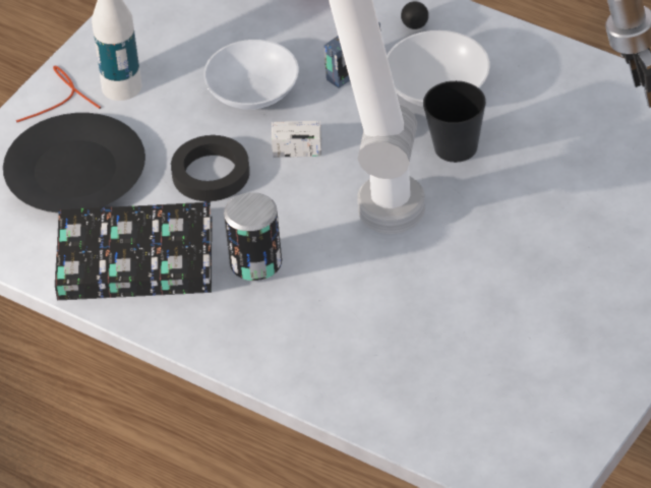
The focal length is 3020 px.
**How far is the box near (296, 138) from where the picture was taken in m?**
4.38

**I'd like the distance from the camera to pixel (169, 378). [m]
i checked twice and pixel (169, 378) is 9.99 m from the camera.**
9.99

